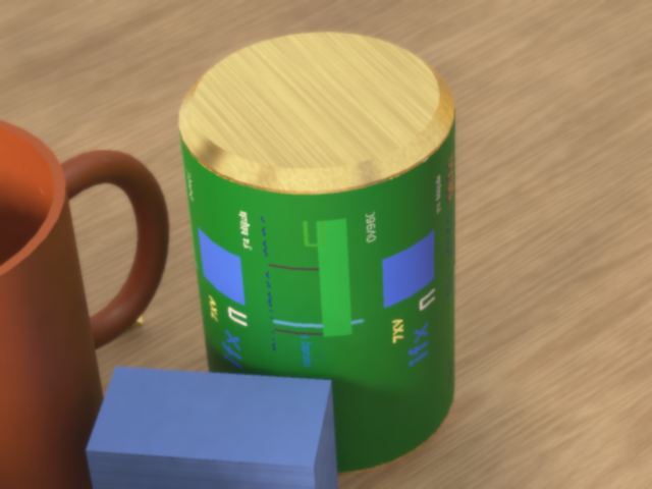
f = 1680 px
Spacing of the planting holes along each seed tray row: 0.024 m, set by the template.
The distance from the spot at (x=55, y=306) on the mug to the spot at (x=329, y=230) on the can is 0.075 m.
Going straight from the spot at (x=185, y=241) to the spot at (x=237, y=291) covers 0.131 m.
